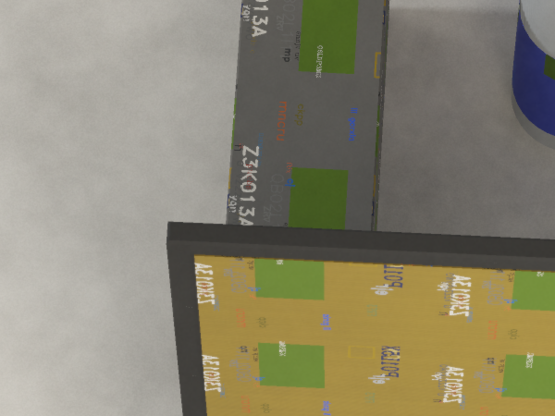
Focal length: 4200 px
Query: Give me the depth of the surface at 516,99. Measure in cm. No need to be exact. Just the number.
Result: 189
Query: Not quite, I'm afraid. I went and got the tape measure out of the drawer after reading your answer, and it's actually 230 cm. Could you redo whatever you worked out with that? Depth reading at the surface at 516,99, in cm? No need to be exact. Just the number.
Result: 230
